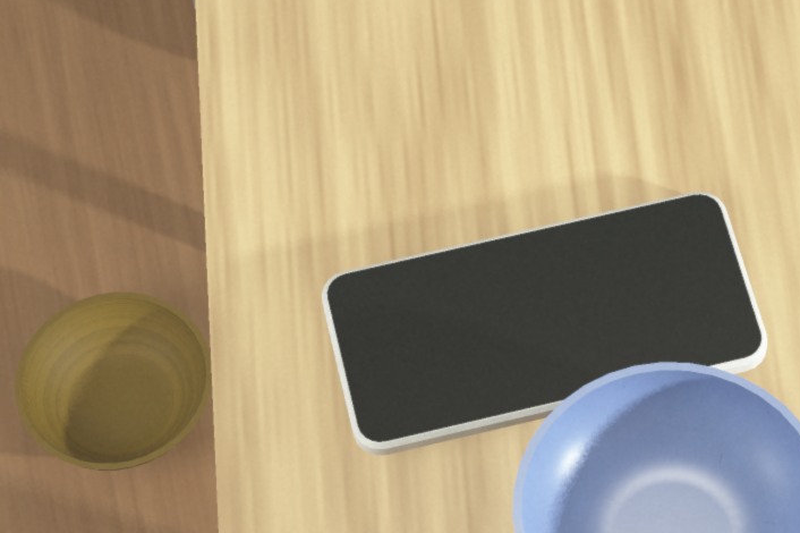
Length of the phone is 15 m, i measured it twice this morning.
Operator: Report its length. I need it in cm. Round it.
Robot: That 15 m doesn't fit this picture. I'd estimate 15 cm.
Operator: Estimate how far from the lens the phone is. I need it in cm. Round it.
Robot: 103 cm
